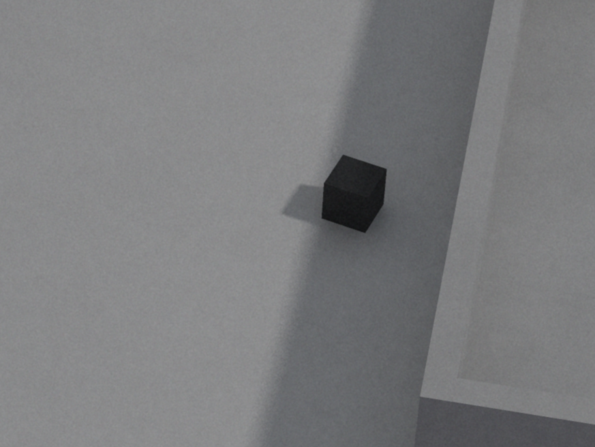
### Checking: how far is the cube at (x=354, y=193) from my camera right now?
about 100.7 cm

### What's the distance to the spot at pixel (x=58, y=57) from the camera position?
about 110 cm

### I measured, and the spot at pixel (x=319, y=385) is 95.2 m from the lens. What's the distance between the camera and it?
I think there's been a mix-up: it looks like 95.2 cm, not 95.2 m.

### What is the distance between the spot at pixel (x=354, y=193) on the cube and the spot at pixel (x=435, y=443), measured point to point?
about 17.4 cm

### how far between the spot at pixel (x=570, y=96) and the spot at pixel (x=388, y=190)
about 11 cm

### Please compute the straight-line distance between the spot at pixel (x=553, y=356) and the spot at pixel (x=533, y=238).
about 7.1 cm

